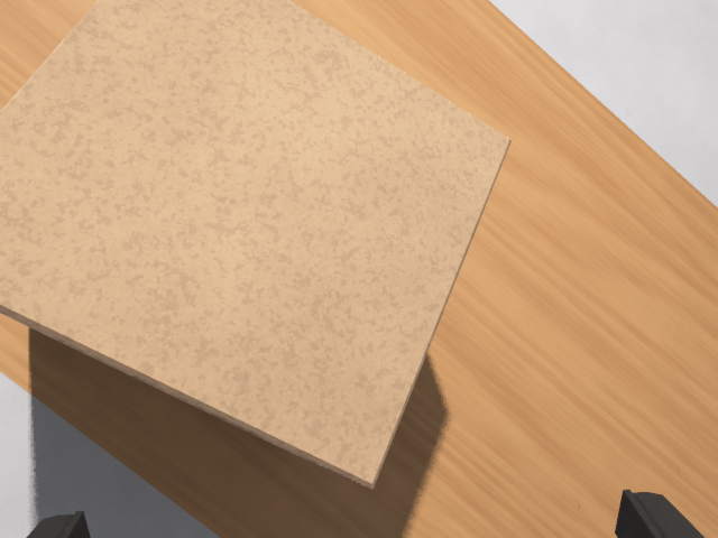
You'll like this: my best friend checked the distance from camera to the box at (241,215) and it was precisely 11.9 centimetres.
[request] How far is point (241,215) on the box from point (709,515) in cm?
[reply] 27.5 cm.
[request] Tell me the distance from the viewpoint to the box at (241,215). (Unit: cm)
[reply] 11.9 cm.
